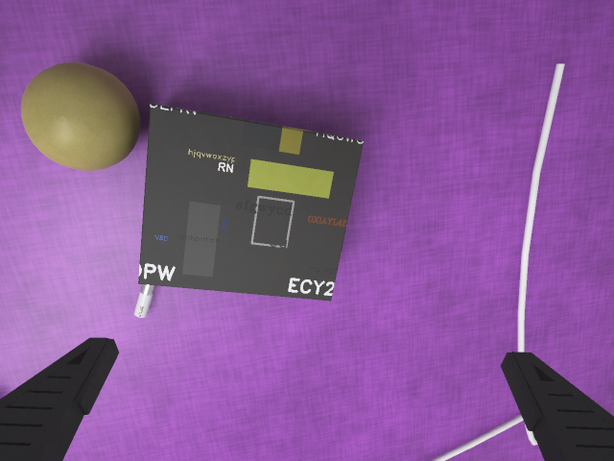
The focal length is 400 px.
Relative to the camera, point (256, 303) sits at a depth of 13.7 inches.
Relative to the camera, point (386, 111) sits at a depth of 12.6 inches.
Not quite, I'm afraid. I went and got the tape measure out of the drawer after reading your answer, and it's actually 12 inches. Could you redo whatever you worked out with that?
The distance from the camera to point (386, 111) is 12 inches.
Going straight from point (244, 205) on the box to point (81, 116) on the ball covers 4 inches.
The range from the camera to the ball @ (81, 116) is 8.5 inches.
